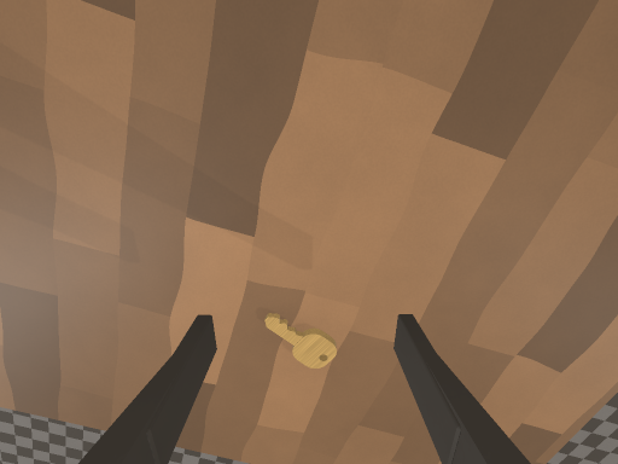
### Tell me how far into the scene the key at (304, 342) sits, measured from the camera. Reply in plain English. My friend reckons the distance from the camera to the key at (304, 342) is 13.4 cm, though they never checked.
Somewhere near 11.9 cm.

